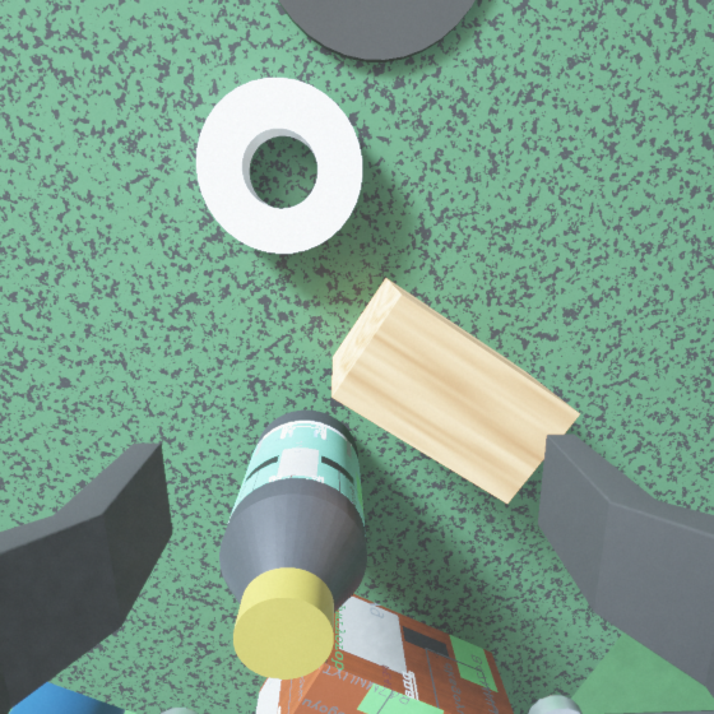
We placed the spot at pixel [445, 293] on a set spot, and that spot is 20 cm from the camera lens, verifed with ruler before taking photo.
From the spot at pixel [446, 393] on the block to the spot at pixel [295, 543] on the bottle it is 6.5 cm.
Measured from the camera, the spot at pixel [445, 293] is 20 cm away.
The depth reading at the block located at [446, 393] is 15.9 cm.
